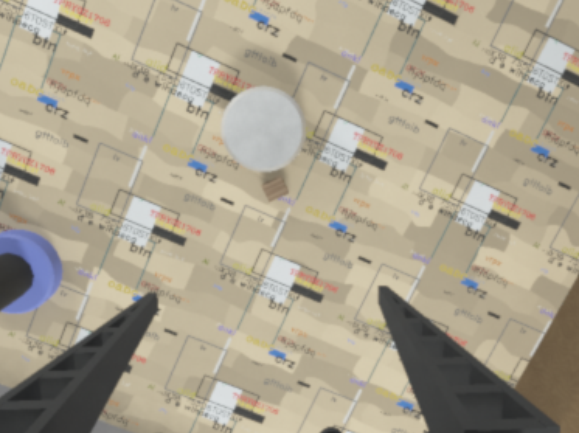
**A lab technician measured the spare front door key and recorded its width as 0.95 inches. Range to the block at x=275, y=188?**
17.5 inches from the camera.

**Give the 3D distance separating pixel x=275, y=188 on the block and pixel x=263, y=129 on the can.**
That's roughly 2.6 inches.

